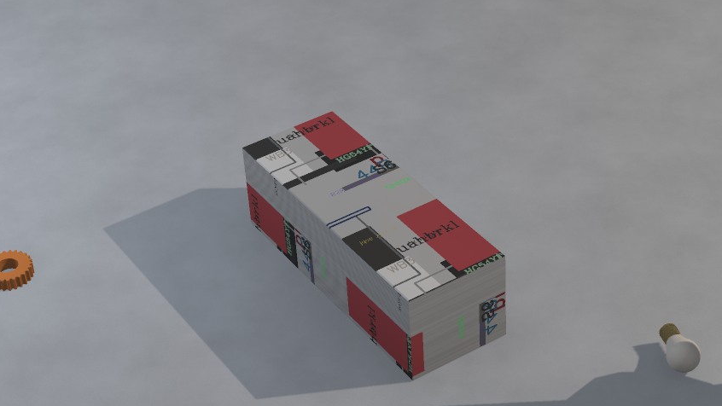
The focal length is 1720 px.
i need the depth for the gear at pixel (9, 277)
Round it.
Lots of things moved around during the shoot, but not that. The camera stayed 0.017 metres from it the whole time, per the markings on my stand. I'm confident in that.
That 0.017 metres doesn't fit this picture. I'd estimate 1.18 metres.
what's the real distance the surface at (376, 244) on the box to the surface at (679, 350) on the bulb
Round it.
0.2 metres.
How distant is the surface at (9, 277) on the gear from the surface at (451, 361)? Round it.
0.31 metres.
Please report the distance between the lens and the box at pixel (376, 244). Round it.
1.09 metres.
